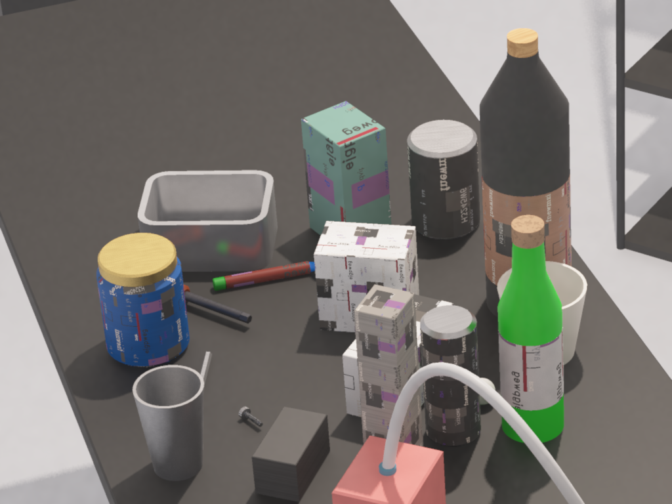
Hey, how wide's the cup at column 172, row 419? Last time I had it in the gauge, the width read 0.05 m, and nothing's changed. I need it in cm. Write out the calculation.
Real size = 5.0 cm, as given
No estimate is needed, so the answer is 5.0 cm.
